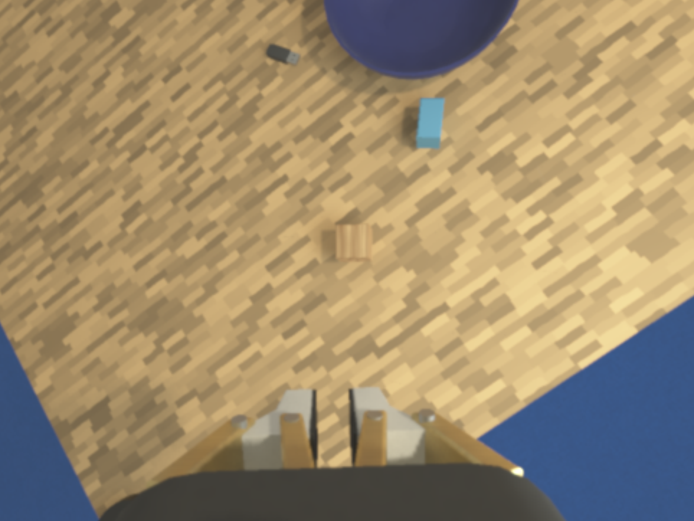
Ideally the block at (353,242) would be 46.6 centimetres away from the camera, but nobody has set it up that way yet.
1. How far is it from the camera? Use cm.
39.8 centimetres
